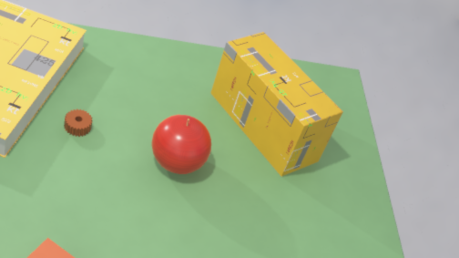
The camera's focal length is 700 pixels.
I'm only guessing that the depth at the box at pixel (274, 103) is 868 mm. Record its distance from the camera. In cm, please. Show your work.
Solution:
True size ≈ 11.1 cm
Edge pixels: (242, 131), (302, 71)
Size in the image = √((302 - 242)² + (131 - 71)²) = 85 px
Depth = focal length × true size / size in the image = 700 × 11.1 / 85 = 91.4 cm
